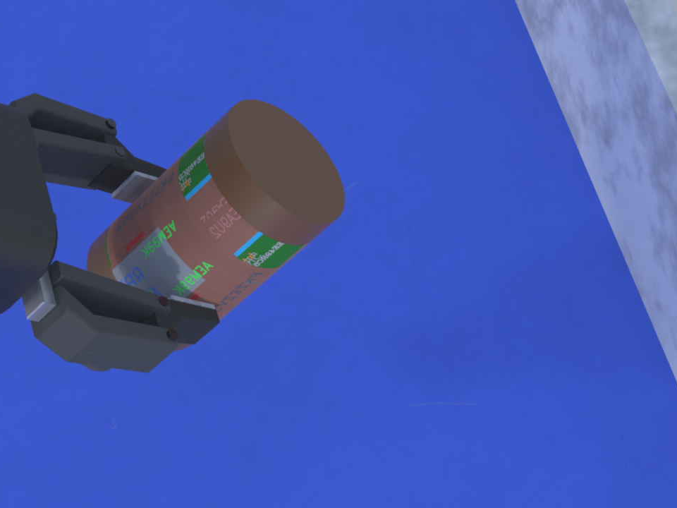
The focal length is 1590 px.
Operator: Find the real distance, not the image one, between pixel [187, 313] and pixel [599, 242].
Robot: 0.28 m
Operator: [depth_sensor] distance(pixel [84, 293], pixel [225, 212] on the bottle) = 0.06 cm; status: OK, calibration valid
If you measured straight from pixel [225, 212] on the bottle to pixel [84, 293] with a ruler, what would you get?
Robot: 0.06 cm can't be right. It looks like about 0.06 m.
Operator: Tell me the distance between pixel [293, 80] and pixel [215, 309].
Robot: 0.26 m
